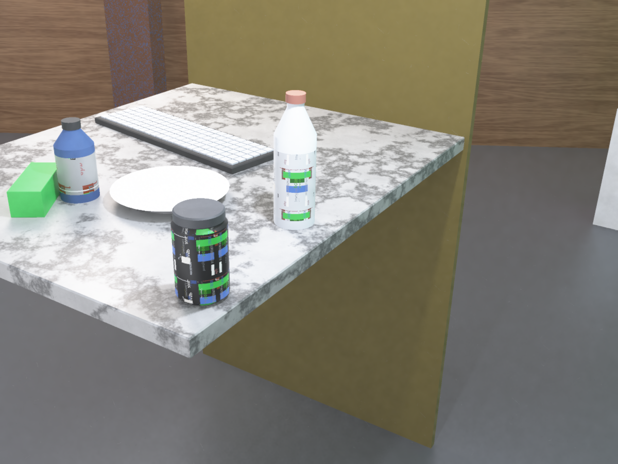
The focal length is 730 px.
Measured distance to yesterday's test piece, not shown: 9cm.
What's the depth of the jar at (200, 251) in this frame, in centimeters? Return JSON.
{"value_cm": 89}
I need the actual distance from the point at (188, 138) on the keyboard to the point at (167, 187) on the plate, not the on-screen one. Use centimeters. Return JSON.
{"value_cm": 22.3}
